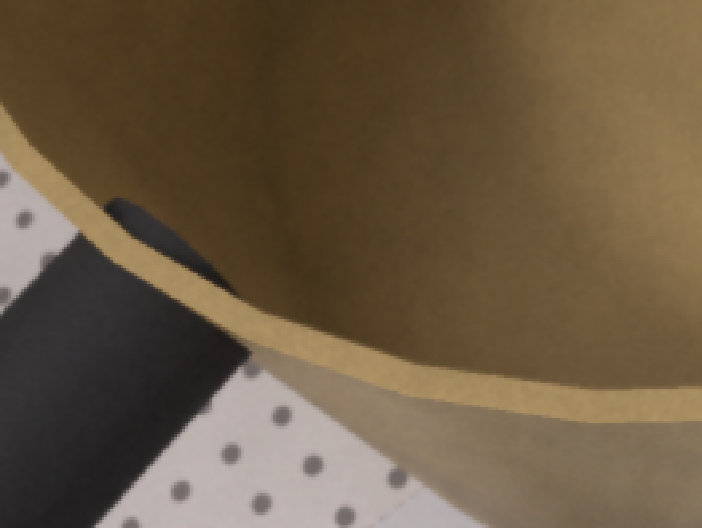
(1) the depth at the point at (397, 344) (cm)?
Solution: About 30.2cm
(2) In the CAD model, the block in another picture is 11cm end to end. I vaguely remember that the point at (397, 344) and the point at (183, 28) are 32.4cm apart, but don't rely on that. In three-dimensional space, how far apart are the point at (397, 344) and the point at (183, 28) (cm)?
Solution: About 5.9cm
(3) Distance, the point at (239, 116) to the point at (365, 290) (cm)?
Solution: About 3.6cm
